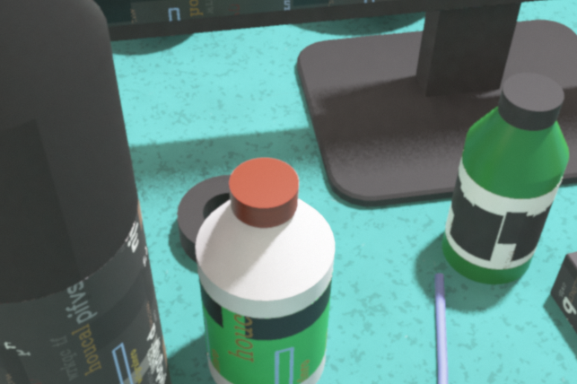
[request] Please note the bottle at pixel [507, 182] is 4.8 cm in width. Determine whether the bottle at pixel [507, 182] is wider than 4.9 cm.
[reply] no
